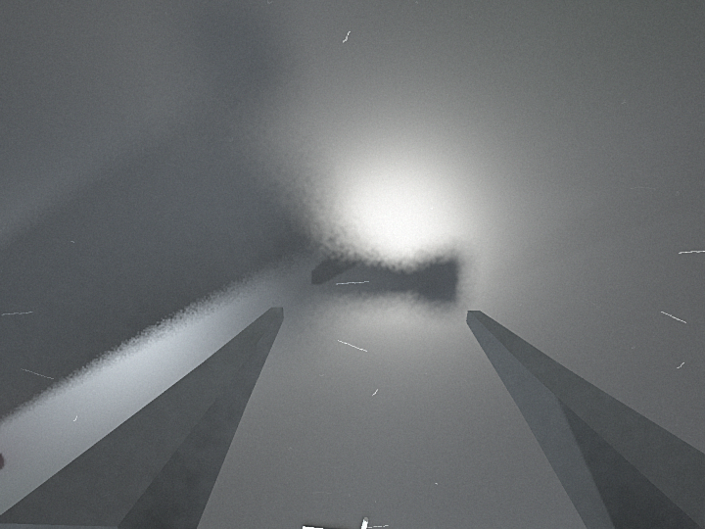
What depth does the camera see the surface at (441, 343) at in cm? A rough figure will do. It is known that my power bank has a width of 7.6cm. The depth is 19cm.
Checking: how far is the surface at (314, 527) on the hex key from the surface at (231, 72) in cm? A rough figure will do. Close to 32cm.
